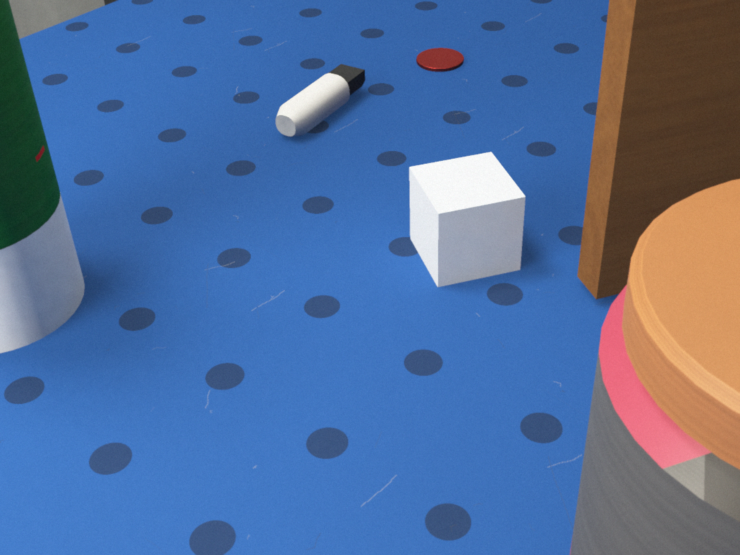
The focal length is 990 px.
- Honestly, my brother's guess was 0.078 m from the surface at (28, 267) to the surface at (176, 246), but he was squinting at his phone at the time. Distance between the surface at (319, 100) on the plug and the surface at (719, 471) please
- approximately 0.316 m
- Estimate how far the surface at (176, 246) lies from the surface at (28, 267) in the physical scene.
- approximately 0.069 m
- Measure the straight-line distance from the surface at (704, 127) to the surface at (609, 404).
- approximately 0.162 m
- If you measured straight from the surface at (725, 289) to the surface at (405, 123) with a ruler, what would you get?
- approximately 0.293 m
